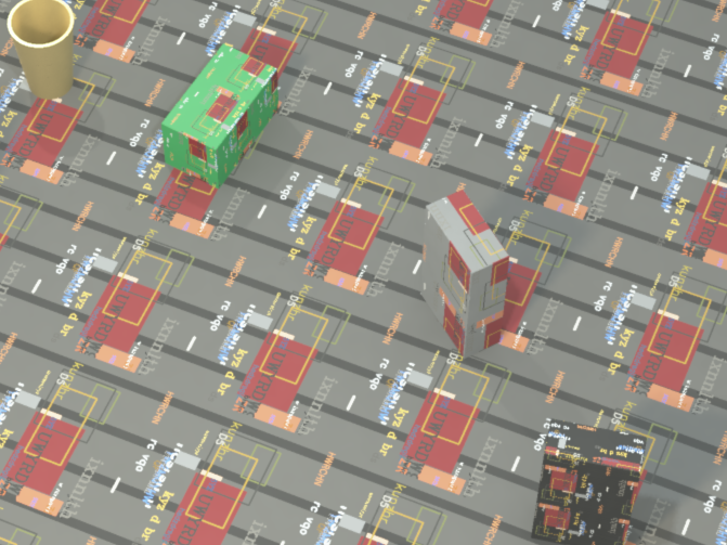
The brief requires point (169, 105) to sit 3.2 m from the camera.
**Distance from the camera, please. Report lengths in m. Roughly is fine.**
2.6 m

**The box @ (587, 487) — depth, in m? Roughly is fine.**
2.2 m

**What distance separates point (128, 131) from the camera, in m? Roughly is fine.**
2.6 m

